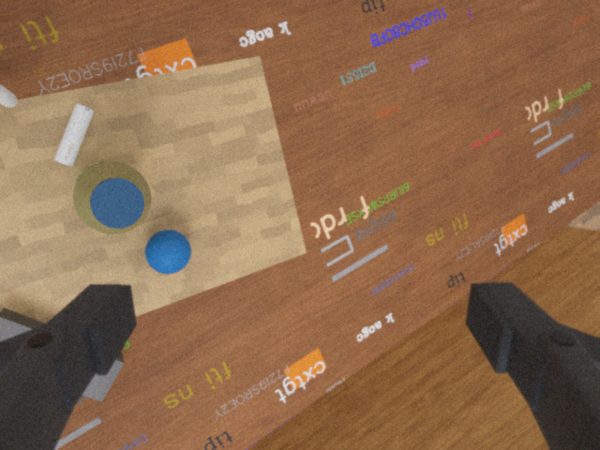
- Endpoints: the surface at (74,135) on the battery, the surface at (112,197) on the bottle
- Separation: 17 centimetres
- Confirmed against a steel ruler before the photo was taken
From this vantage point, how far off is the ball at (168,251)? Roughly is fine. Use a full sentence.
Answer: Seen from the camera, the ball at (168,251) lies at a depth of 49 centimetres.
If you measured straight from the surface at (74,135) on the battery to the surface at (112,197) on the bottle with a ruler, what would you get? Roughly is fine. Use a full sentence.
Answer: A straight line from the surface at (74,135) on the battery to the surface at (112,197) on the bottle would be 17 centimetres long.
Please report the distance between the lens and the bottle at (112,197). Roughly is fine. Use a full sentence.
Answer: Seen from the camera, the bottle at (112,197) lies at a depth of 34 centimetres.
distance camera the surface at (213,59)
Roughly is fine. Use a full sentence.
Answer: The camera is separated from the surface at (213,59) by 53 centimetres.
